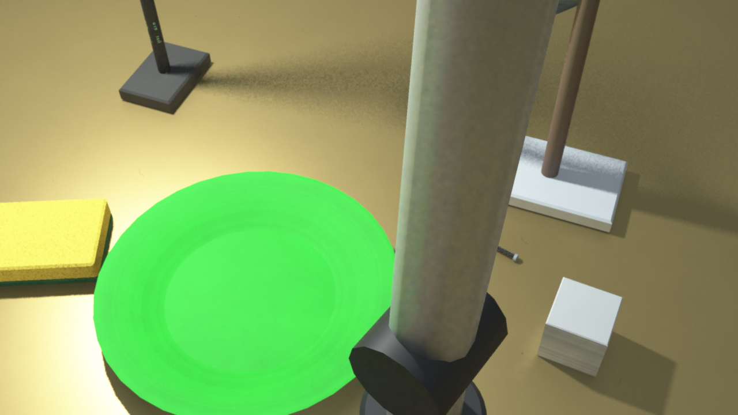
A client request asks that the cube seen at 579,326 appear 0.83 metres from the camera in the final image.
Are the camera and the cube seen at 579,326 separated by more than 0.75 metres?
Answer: no
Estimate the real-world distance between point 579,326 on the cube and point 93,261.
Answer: about 0.384 metres
